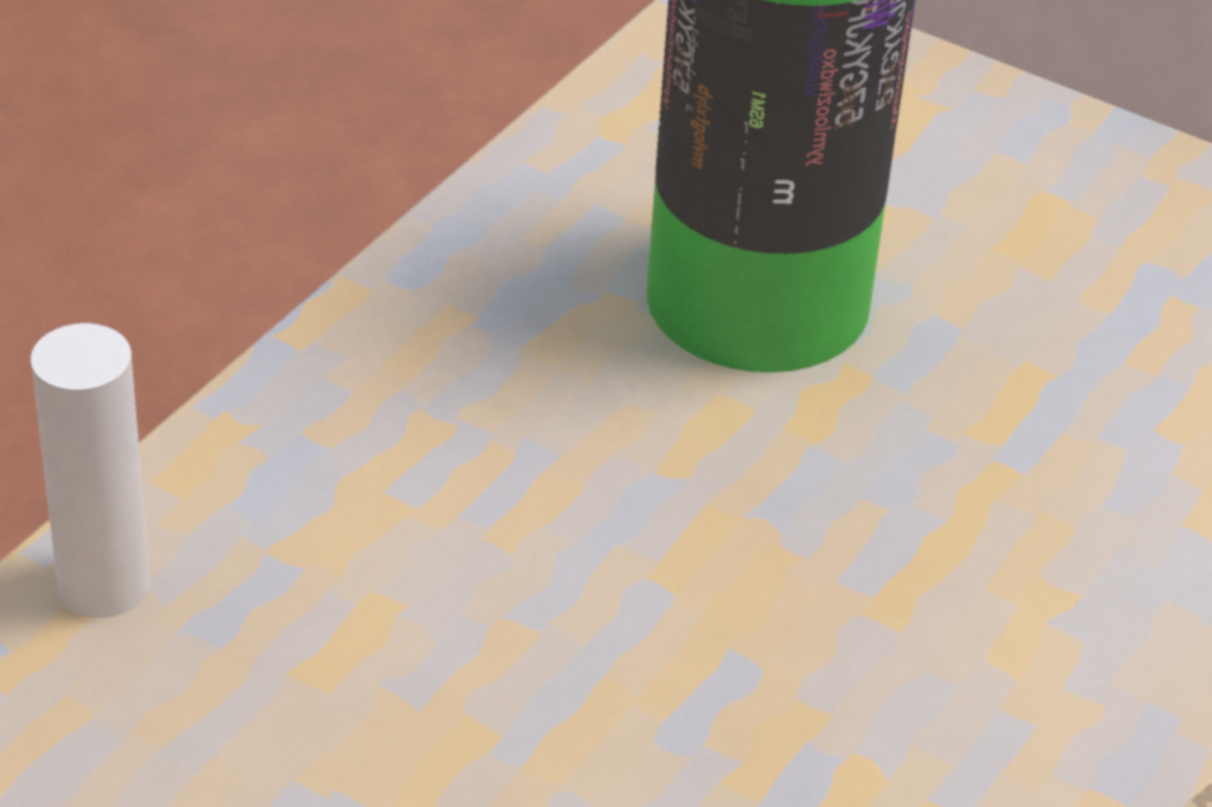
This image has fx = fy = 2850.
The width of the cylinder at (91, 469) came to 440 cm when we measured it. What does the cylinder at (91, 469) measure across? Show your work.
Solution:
440 cm can't be right, so I'll go by the picture.
Distance ≈ 64.7 cm
Edge pixels: (45, 474), (140, 466)
Size in the image = √((140 − 45)² + (474 − 466)²) = 95 px
Physical size = distance × size in the image ÷ focal length = 64.7 × 95 ÷ 2850 = 2.2 cm
